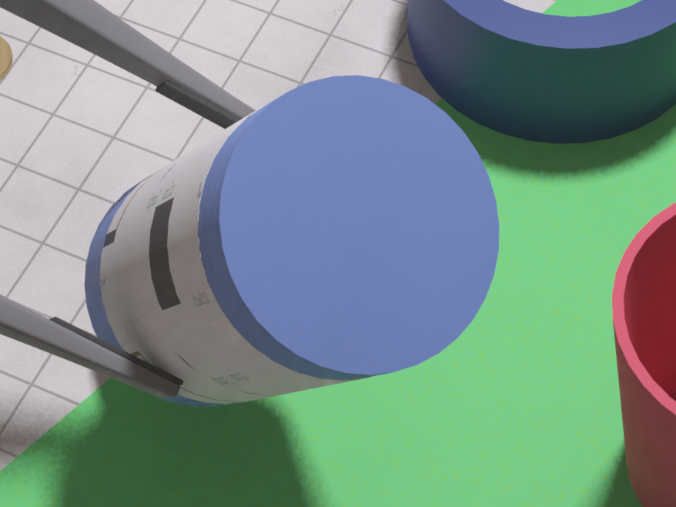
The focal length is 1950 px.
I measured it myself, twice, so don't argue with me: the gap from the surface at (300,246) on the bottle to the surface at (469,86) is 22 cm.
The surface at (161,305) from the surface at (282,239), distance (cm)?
6 cm
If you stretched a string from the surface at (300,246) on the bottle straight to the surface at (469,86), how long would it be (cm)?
22 cm
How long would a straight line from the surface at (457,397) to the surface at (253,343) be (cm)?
17 cm
